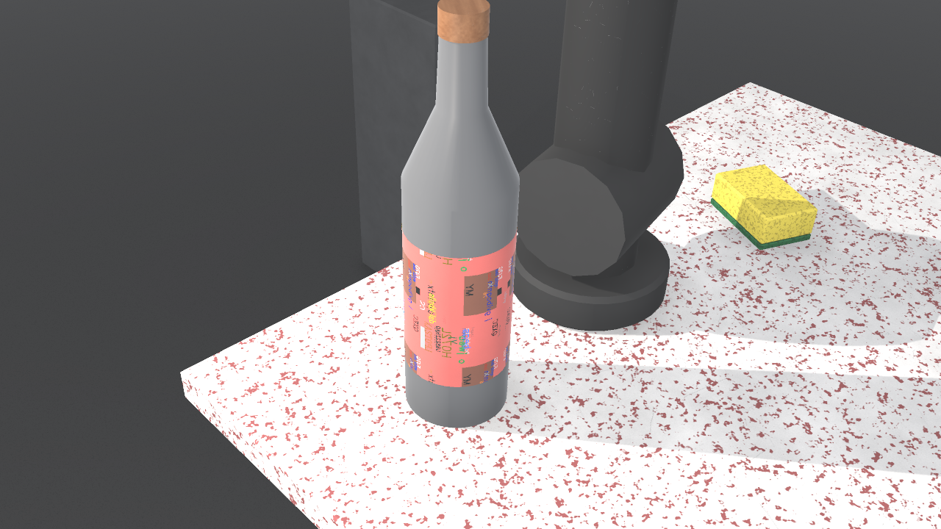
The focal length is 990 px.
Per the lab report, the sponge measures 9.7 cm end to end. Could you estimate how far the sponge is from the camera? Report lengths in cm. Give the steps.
True size ≈ 9.7 cm (from the question)
Edges: (721, 173), (801, 240)
Apparent size = √((801 - 721)² + (240 - 173)²) = 104 px
Depth = focal length × true size / apparent size = 990 × 9.7 / 104 = 92.3 cm
